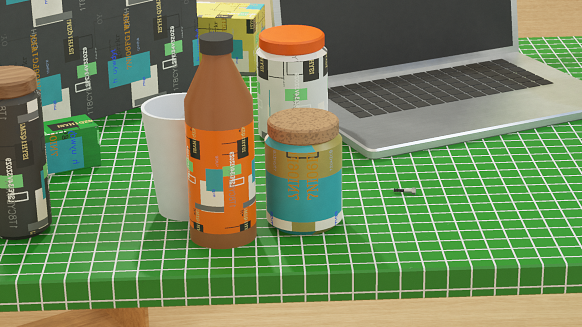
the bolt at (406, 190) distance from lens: 1.4 m
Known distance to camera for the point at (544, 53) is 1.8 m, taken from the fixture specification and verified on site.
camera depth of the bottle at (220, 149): 1.2 m
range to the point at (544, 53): 1.8 m
